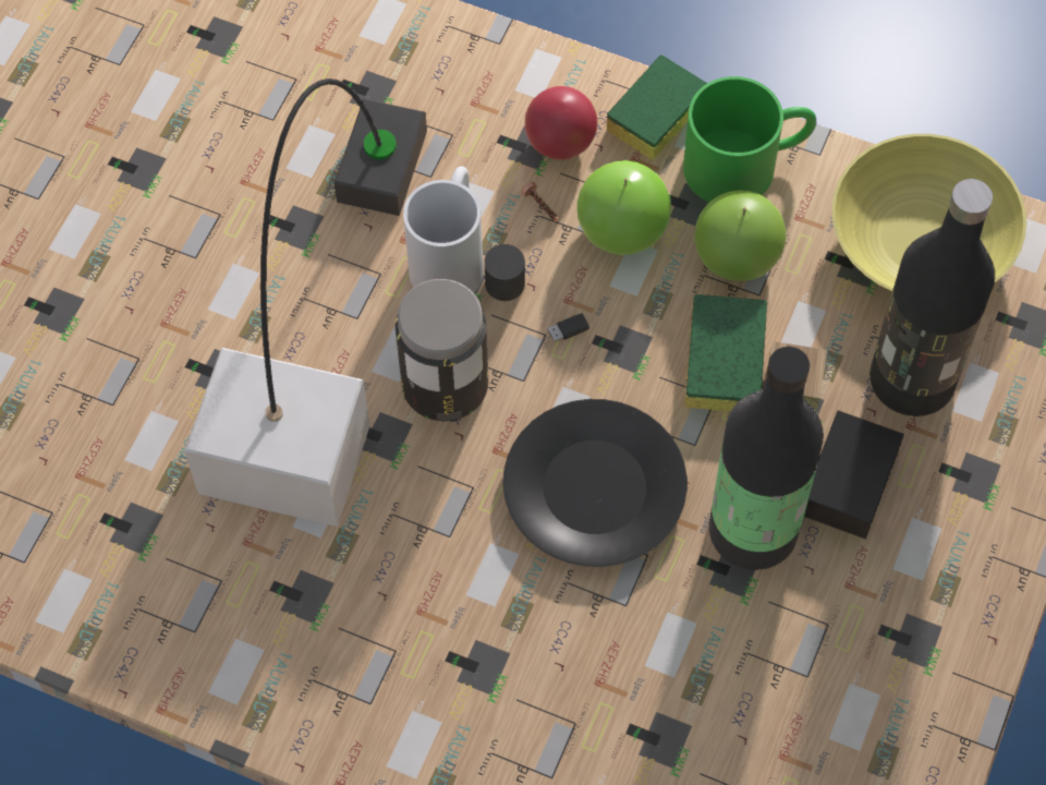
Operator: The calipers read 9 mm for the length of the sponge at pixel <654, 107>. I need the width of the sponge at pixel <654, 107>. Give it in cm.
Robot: 6 cm
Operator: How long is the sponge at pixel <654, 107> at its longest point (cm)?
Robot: That 9 mm doesn't fit this picture. I'd estimate 9 cm.
